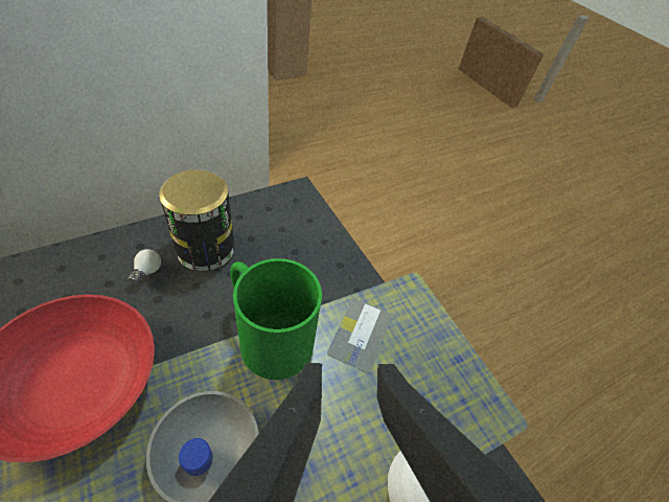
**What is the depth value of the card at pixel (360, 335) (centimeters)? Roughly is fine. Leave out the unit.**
48

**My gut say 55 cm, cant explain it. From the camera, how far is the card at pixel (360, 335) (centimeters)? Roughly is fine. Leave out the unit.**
48

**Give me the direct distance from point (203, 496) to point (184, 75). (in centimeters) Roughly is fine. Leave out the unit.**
57

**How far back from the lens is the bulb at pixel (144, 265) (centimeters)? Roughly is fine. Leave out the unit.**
48

